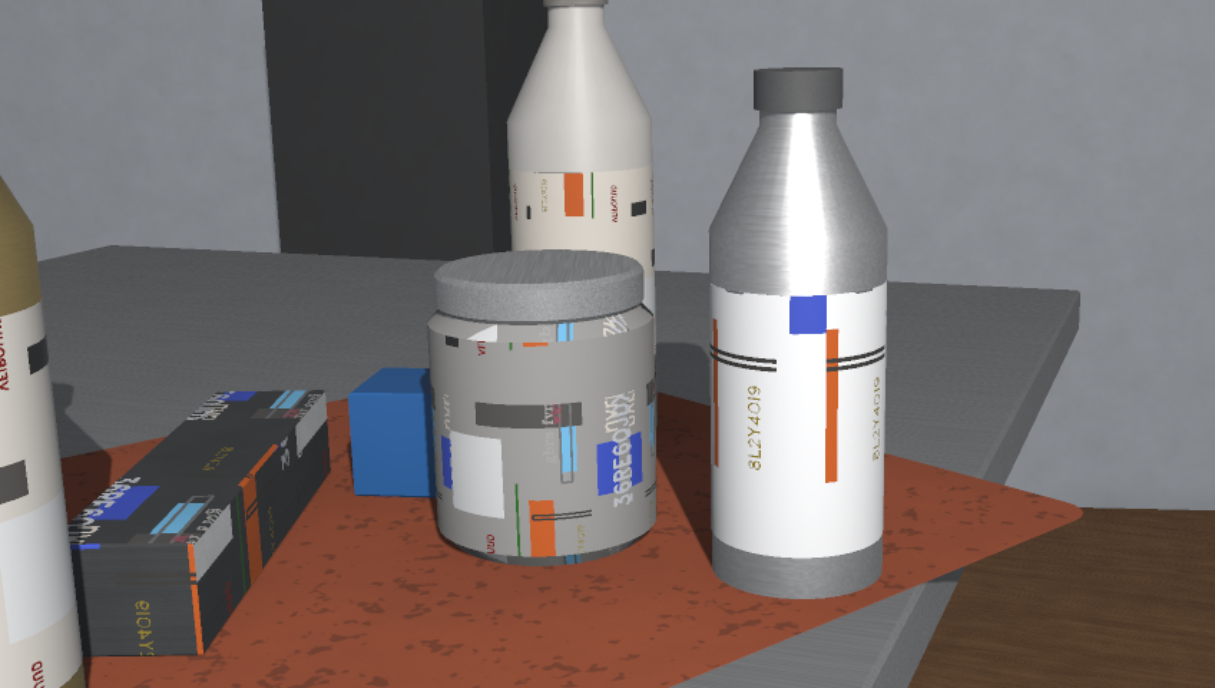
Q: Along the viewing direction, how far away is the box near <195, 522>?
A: About 485 millimeters
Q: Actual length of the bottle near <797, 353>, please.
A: About 179 millimeters
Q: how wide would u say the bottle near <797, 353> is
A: About 60 millimeters
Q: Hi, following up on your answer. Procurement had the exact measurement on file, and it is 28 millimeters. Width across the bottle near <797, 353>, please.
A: 28 millimeters
